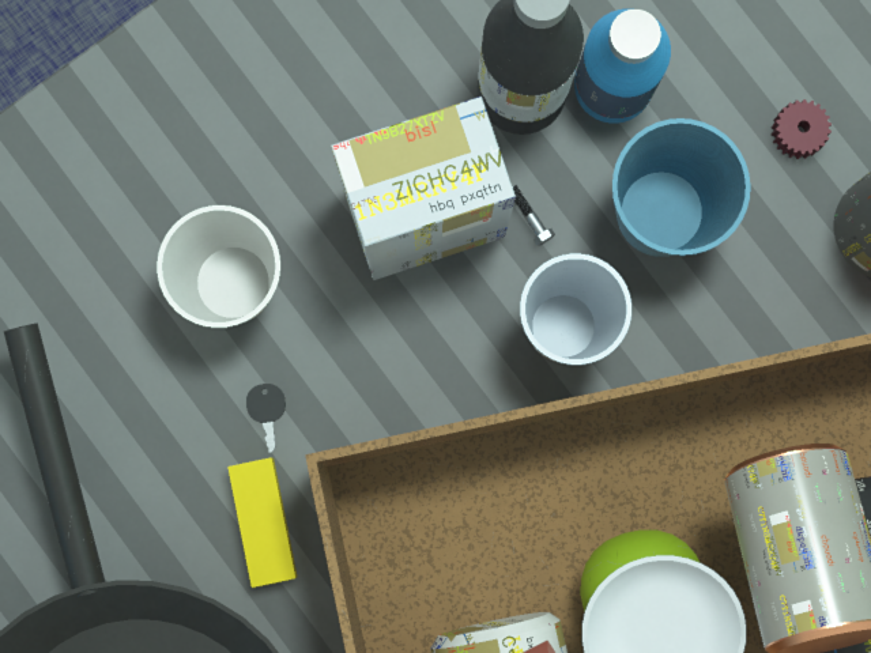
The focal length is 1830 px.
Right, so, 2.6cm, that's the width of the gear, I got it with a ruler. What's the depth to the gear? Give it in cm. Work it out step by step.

True size = 2.6 cm (from the question)
Endpoints: (781, 109), (820, 147)
Size in pixels = sqrt((820 - 781)**2 + (147 - 109)**2) = 54 px
Depth = focal length * true size / size in pixels = 1830 * 2.6 / 54 = 88.1 cm
